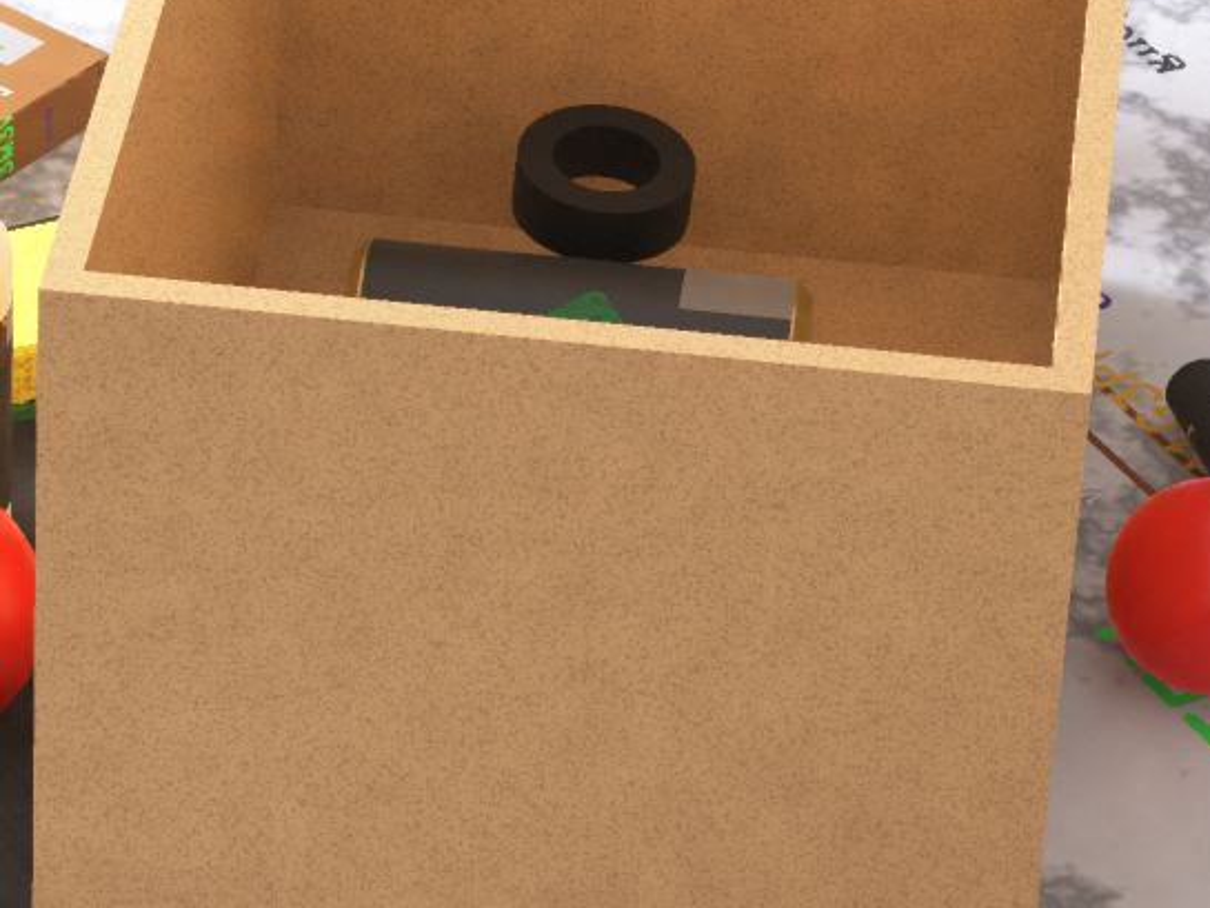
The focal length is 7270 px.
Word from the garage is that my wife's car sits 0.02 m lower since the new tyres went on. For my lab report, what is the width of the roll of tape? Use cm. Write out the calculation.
Distance from the camera ~ 212.4 cm
Edges: (516, 171), (690, 193)
Size in the image = sqrt((690 - 516)**2 + (193 - 171)**2) = 175 px
True size = distance from the camera * size in the image / focal length = 212.4 * 175 / 7270 = 5.1 cm
